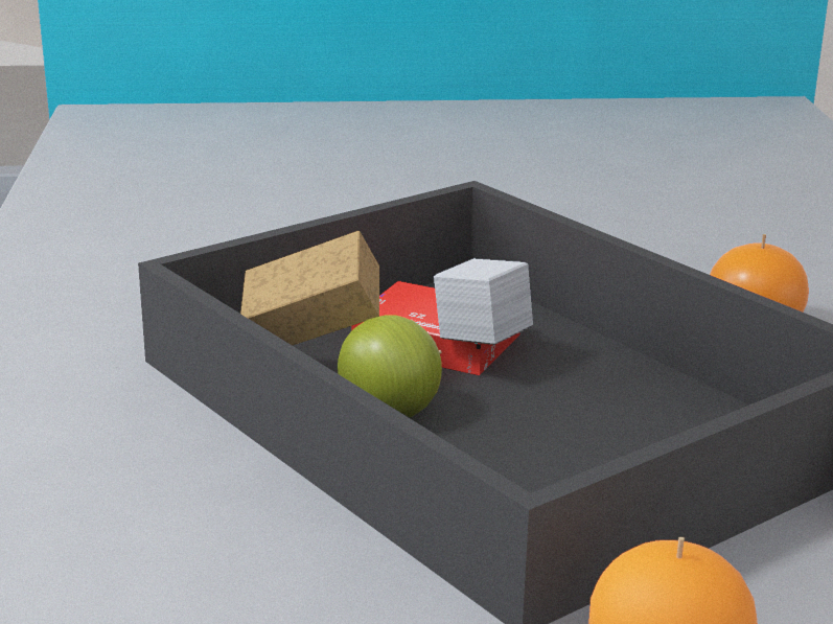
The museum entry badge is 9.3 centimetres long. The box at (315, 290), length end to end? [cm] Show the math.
Depth ~ 93.5 cm
Edges: (246, 317), (379, 269)
Apparent size = sqrt((379 - 246)**2 + (317 - 269)**2) = 141 px
Focal length ~ 1450 px
Physical size = depth * apparent size / focal length = 93.5 * 141 / 1450 = 9.1 cm
